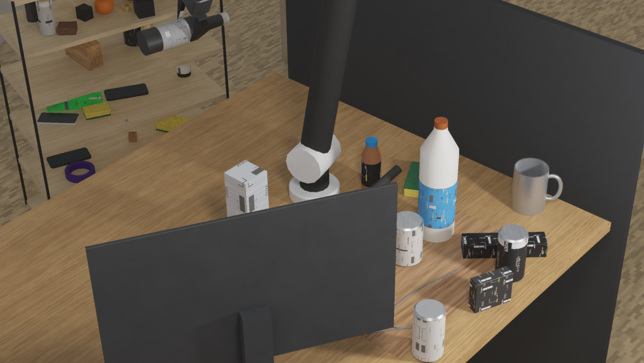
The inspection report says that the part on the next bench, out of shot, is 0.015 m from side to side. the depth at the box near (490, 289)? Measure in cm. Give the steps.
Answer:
Physical size ≈ 10.1 cm
Opposite edges: (468, 297), (512, 282)
Size in the image = √((512 − 468)² + (297 − 282)²) = 46 px
Focal length ≈ 1170 px
Distance from the camera = focal length × physical size ÷ size in the image = 1170 × 10.1 ÷ 46 = 256.9 cm
